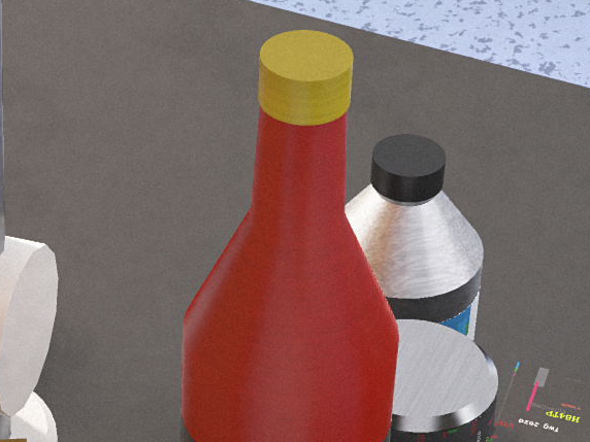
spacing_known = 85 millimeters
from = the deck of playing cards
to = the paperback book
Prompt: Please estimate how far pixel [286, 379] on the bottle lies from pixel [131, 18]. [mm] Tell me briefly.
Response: Just about 570 millimetres.

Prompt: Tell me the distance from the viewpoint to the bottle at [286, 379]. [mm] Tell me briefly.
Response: Maybe 807 millimetres.

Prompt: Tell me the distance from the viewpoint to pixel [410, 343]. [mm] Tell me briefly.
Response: Its depth is about 937 millimetres.

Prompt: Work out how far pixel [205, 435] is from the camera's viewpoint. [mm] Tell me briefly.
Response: Maybe 836 millimetres.

